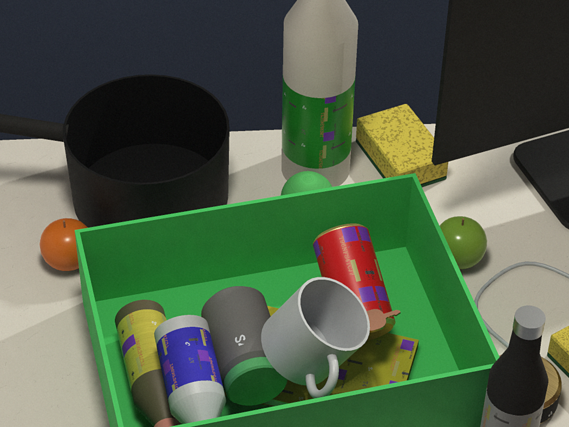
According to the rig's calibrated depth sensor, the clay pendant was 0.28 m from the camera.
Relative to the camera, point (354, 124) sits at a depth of 2.4 m.
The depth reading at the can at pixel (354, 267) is 1.72 m.
